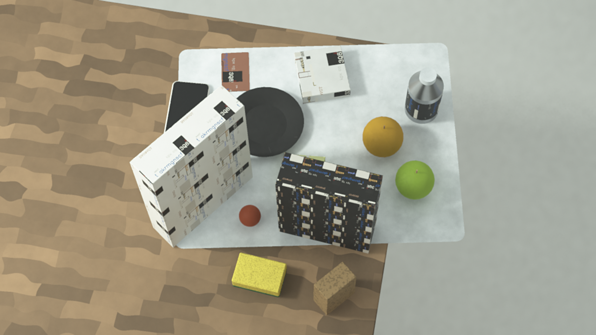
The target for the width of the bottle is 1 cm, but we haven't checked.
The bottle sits 198 cm from the camera.
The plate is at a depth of 207 cm.
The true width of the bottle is 6 cm.
